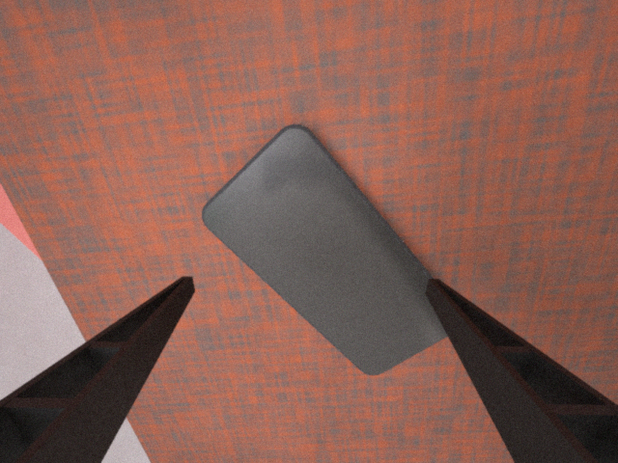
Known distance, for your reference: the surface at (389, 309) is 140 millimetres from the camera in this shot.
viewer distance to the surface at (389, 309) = 140 millimetres
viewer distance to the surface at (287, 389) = 175 millimetres
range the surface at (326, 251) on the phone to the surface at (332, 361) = 77 millimetres
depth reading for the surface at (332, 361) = 164 millimetres
